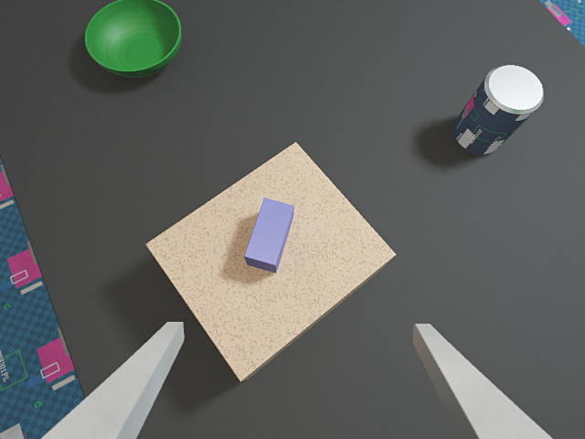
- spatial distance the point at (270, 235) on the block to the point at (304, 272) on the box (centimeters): 6
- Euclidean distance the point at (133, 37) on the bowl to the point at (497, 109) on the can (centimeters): 55
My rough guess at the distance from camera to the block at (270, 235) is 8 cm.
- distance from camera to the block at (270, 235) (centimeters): 41
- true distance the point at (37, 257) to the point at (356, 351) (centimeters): 43
